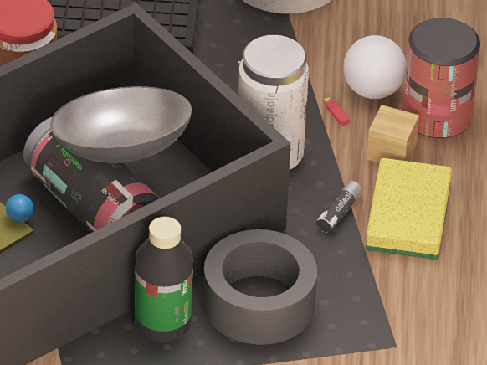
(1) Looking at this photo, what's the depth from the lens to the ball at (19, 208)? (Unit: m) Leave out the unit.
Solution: 3.36
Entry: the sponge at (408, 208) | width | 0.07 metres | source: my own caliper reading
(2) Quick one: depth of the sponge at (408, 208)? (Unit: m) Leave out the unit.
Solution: 3.19
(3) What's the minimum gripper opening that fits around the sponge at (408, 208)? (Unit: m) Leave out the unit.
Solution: 0.07
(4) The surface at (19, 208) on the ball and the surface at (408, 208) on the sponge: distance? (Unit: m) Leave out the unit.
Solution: 0.37
